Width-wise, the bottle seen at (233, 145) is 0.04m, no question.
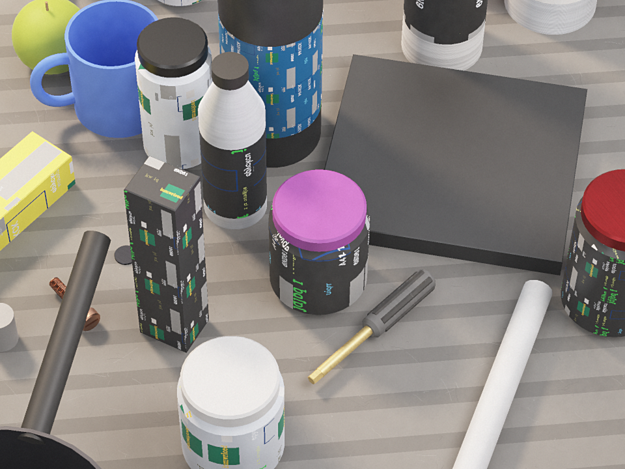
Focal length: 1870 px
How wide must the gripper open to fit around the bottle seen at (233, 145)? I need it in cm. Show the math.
Actual span ≈ 4.0 cm (given)
So the width is 4.0 cm.
